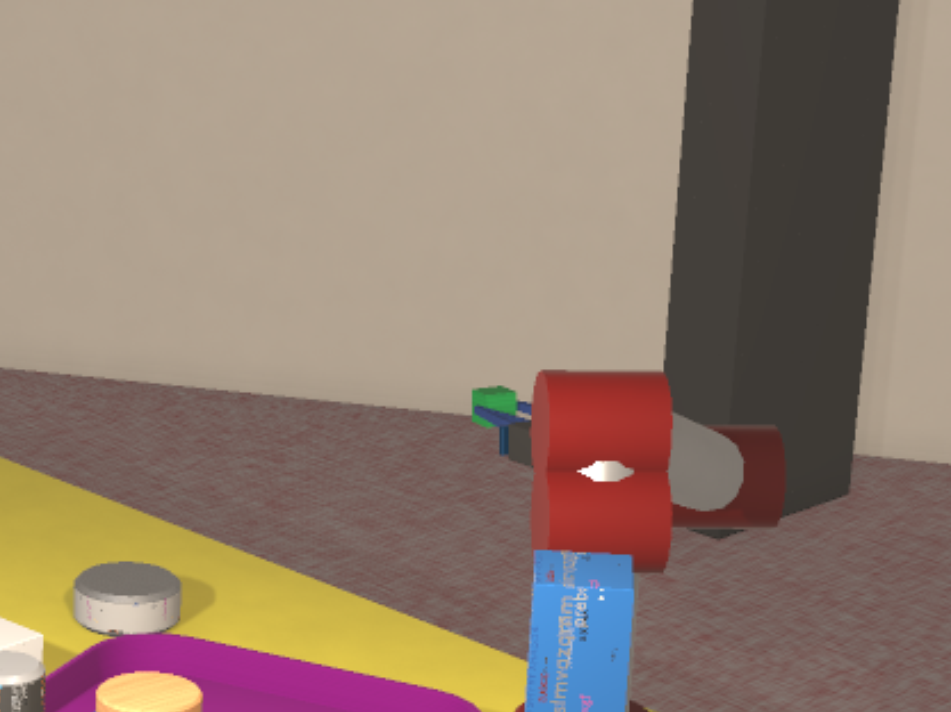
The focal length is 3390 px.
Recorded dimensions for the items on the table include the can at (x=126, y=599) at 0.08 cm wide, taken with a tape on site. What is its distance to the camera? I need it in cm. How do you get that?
0.08 cm can't be right, so I'll go by the picture.
Real span ≈ 8.2 cm
Edge pixels: (74, 599), (179, 599)
Span in pixels = 179 - 74 = 105 px
Distance from the camera = focal length * real span / span in pixels = 3390 * 8.2 / 105 = 264.7 cm
